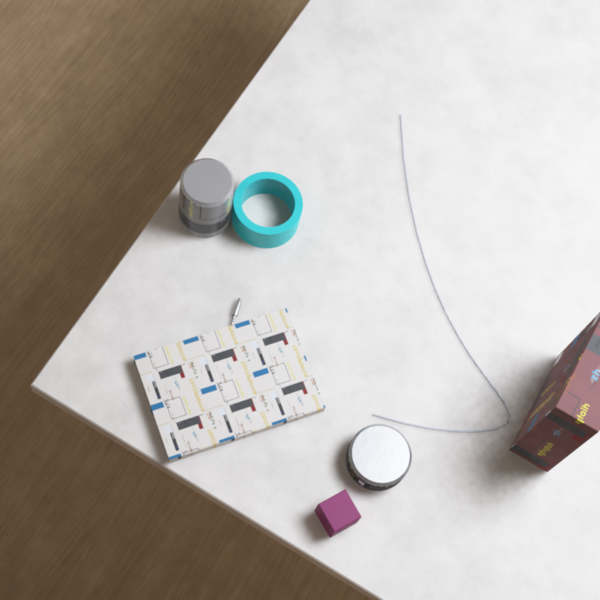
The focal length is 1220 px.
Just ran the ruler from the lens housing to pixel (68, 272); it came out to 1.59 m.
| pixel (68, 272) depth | 1.59 m |
